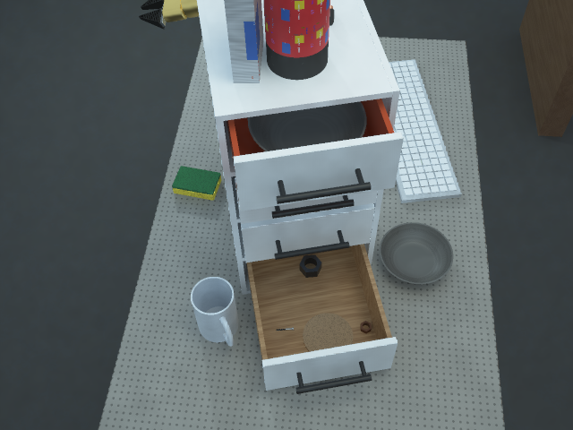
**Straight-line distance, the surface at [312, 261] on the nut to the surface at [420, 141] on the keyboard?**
Around 15.9 in

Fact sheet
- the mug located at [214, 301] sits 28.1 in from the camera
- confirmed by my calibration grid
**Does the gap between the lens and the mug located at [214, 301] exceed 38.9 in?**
No

